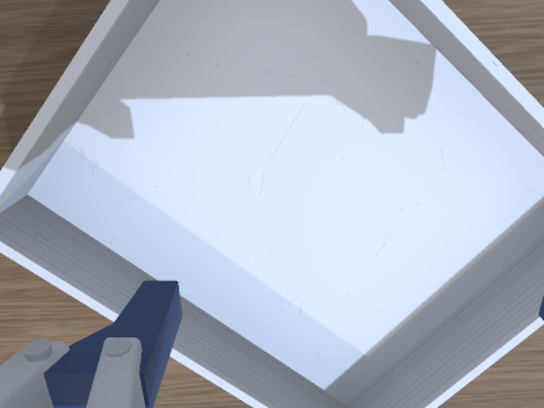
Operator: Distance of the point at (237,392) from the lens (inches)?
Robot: 6.9 in
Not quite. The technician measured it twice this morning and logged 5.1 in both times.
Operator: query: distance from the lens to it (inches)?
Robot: 5.1 in
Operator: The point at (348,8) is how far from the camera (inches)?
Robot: 4.4 in
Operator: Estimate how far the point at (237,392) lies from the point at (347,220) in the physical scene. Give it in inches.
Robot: 2.4 in
